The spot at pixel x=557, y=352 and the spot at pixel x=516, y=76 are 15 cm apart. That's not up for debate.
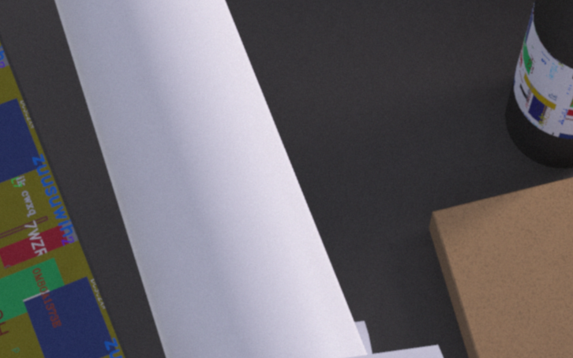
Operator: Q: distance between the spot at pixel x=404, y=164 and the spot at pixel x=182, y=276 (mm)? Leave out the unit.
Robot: 454
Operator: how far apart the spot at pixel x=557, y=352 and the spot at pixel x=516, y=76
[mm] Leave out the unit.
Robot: 150
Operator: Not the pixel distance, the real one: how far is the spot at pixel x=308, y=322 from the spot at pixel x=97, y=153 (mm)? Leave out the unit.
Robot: 479
